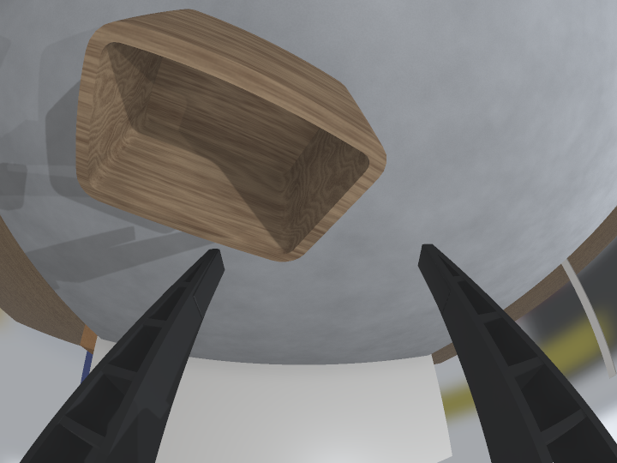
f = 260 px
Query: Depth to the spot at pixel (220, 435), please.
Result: Its depth is about 40.3 cm.
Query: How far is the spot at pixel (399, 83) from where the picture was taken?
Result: Roughly 12.8 cm from the viewpoint.
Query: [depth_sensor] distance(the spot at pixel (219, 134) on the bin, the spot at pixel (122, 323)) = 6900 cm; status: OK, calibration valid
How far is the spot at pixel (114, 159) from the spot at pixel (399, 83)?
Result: My estimate is 15.4 cm.
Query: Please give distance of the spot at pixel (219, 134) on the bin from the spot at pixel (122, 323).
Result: I think there's been a mix-up: it looks like 40.8 cm, not 6900 cm.
